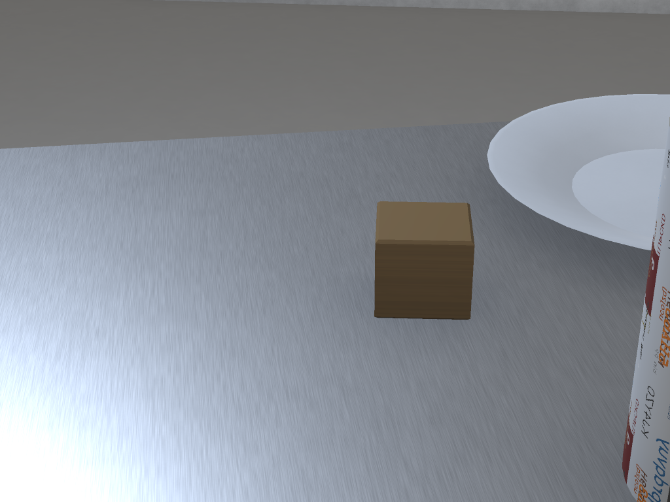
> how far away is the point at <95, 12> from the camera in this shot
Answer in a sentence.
It's roughly 3.862 m from the lens.
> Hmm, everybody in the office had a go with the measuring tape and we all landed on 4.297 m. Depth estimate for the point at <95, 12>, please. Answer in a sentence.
You said it's 4.297 m.
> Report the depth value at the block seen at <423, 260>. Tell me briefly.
Depth: 0.495 m.
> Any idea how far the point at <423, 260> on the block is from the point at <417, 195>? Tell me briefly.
Straight line: 0.136 m.
